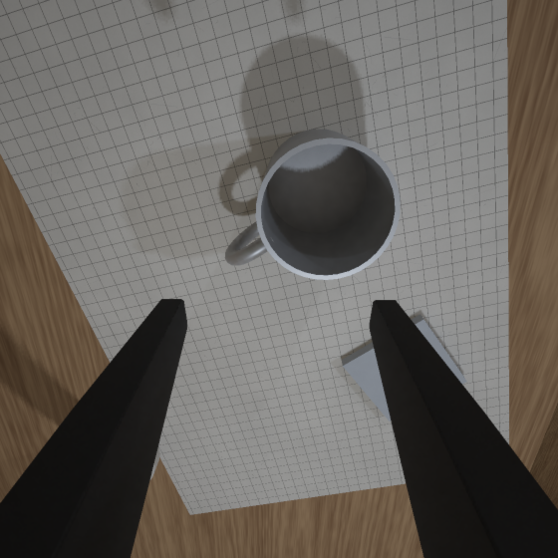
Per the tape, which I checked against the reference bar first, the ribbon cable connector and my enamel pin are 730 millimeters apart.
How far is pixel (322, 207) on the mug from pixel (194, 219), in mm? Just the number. 103
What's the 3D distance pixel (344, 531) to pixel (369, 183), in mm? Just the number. 426
